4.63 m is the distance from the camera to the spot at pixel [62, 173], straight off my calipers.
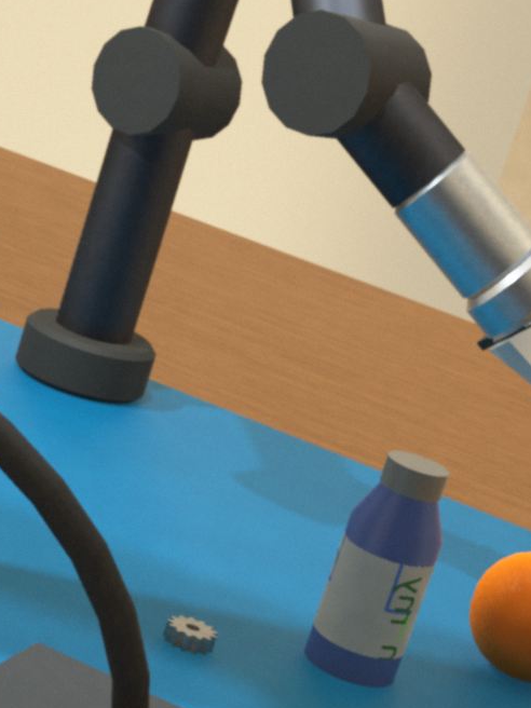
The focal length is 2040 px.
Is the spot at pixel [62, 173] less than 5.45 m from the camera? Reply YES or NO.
YES.
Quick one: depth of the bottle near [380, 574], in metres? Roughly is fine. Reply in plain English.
The distance from the camera to the bottle near [380, 574] is 0.74 m.
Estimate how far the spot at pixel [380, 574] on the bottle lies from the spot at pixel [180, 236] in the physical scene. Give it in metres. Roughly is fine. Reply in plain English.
The segment joining the spot at pixel [380, 574] on the bottle and the spot at pixel [180, 236] has a length of 3.61 m.
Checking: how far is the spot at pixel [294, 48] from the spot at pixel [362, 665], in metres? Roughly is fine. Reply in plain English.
From the spot at pixel [294, 48] to the spot at pixel [362, 665] it is 0.26 m.
